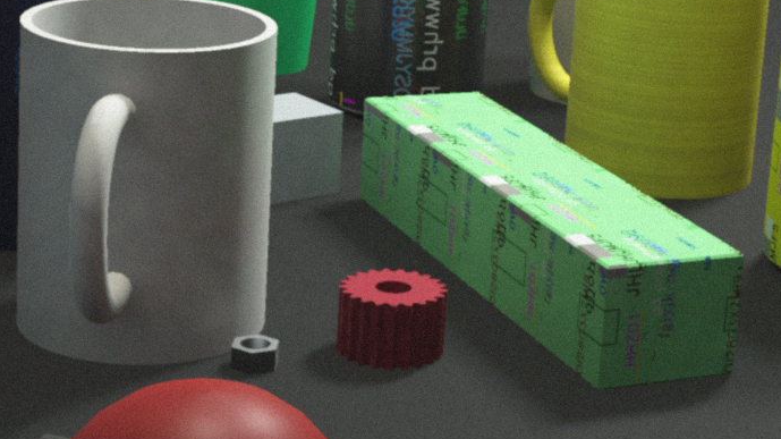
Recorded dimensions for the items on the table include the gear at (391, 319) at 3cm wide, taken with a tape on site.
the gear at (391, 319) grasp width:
3cm
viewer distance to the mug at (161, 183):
56.2cm
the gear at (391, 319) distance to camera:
58cm
